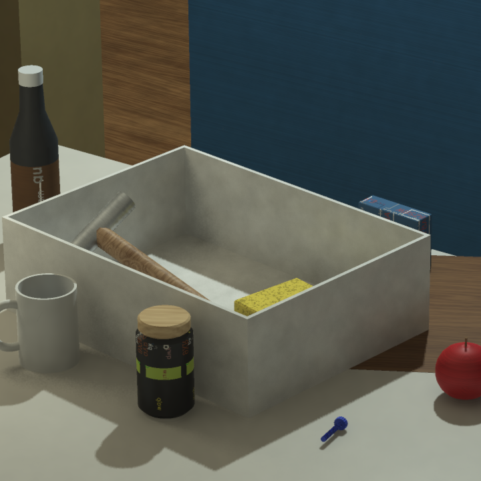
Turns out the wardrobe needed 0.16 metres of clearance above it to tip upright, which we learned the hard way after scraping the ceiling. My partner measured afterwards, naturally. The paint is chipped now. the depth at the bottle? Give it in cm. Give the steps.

Real span ≈ 5.7 cm
Edge pixels: (10, 139), (57, 137)
Span in the image = √((57 - 10)² + (139 - 137)²) = 47 px
Focal length ≈ 2700 px
Depth = focal length × real span / span in the image = 2700 × 5.7 / 47 = 327.4 cm
